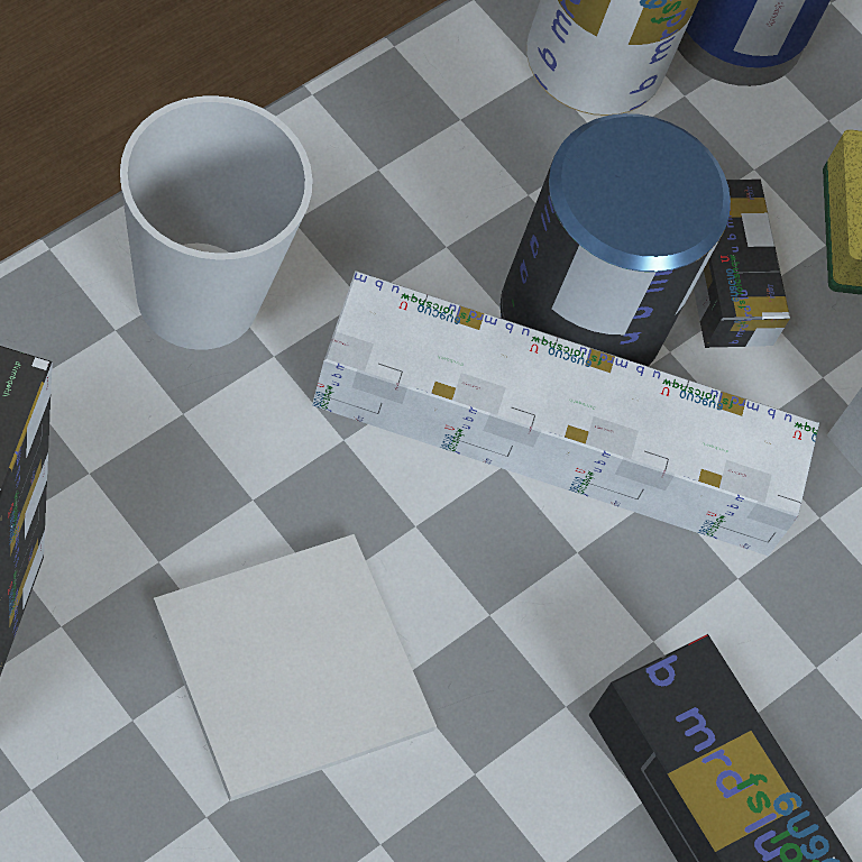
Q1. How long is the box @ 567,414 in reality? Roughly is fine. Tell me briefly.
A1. Probably 20 cm.

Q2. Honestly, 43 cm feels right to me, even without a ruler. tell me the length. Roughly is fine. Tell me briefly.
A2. Estimated 20 cm.

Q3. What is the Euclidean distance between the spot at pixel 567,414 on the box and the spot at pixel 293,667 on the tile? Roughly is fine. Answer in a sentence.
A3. I'd say 15 cm.

